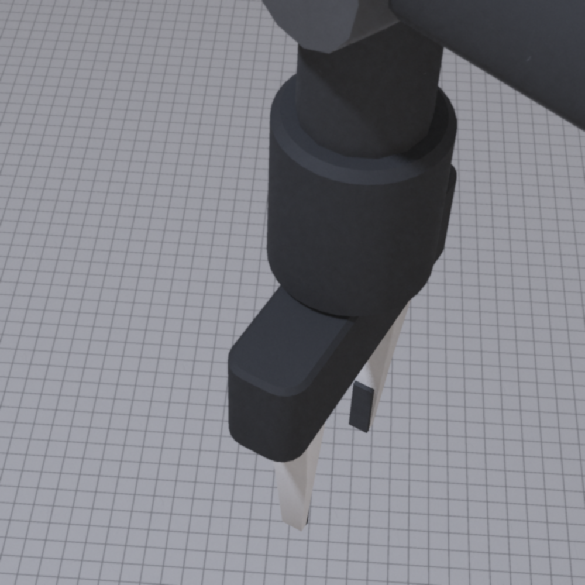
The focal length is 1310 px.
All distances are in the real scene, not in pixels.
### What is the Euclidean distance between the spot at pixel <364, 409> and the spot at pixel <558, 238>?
148.3 cm

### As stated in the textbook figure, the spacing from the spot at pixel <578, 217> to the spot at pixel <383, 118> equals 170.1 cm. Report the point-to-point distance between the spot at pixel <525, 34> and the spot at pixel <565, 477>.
147.2 cm

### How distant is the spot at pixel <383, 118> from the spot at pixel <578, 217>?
170.1 cm

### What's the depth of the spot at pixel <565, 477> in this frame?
170.1 cm

